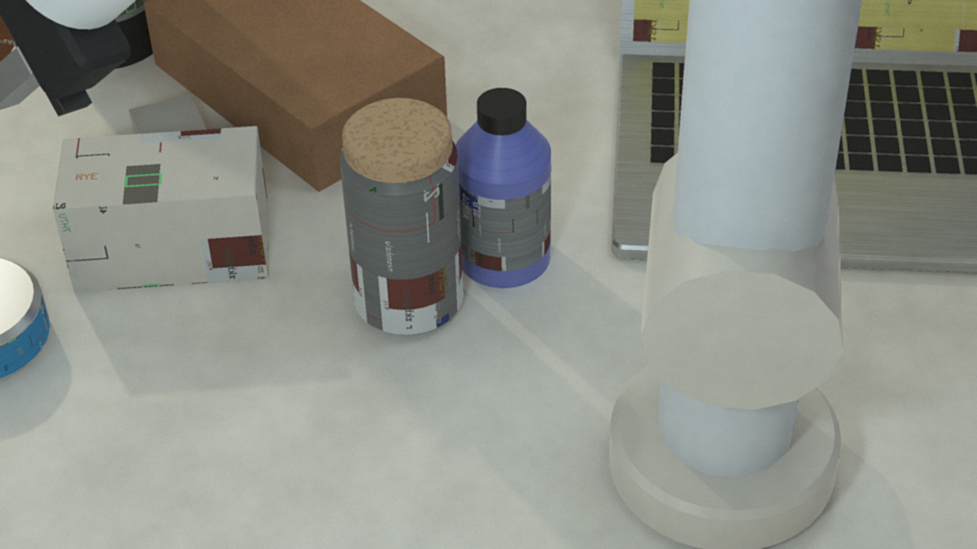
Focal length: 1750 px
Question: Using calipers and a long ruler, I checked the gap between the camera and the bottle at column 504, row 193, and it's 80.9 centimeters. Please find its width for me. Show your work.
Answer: Depth ~ 80.9 cm, as given
Opposite edges: (459, 187), (550, 187)
Size in pixels = 550 - 459 = 91 px
Physical size = depth * size in pixels / focal length = 80.9 * 91 / 1750 = 4.2 cm
